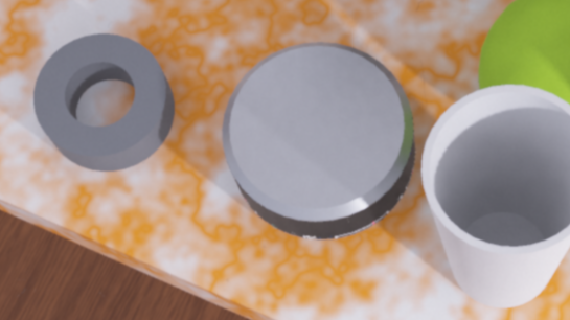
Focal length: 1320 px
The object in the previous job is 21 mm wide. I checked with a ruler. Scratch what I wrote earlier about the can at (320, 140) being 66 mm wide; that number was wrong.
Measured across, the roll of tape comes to 59 mm.
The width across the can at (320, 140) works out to 84 mm.
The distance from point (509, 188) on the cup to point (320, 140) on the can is 86 mm.
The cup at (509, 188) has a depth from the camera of 580 mm.
